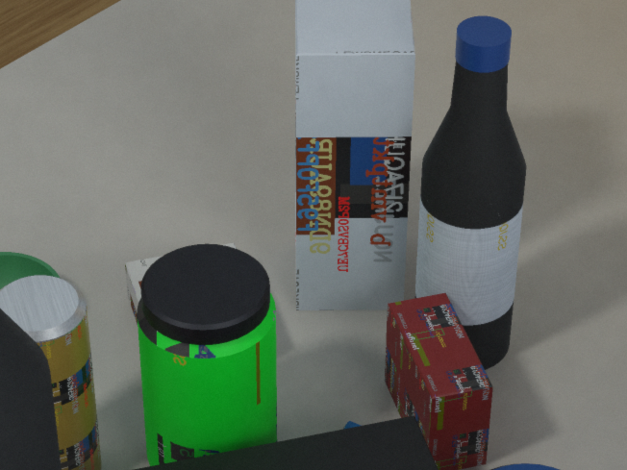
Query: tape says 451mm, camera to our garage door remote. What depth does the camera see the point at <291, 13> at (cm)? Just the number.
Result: 152.3
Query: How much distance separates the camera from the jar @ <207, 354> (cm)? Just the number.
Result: 106.6
